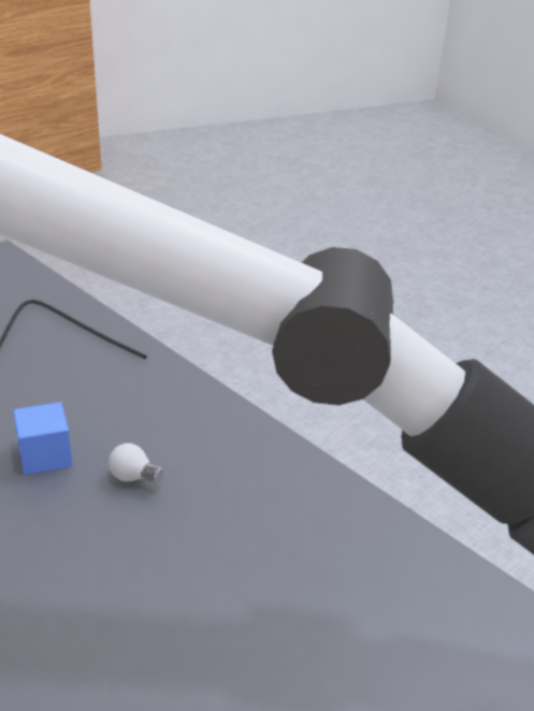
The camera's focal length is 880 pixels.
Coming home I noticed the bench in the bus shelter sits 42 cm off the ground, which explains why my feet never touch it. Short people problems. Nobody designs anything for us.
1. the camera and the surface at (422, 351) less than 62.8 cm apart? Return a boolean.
True
